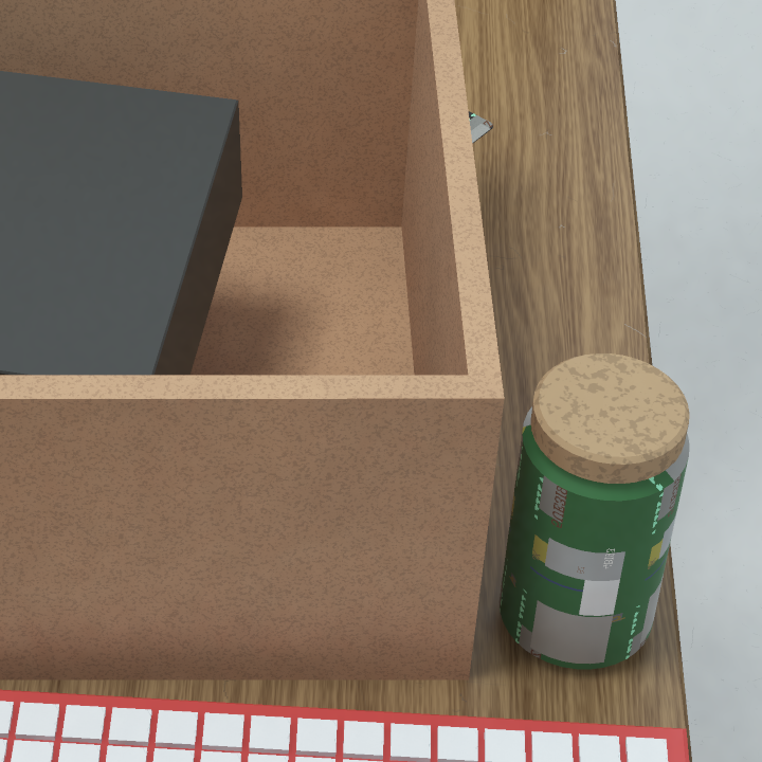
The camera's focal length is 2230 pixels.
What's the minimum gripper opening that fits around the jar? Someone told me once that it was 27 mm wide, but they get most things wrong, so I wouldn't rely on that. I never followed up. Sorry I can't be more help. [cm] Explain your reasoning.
Depth ≈ 89.5 cm
Endpoints: (513, 499), (673, 522)
Size in pixels = sqrt((673 - 513)^2 + (522 - 499)^2) = 162 px
Physical size = depth * size in pixels / focal length = 89.5 * 162 / 2230 = 6.5 cm
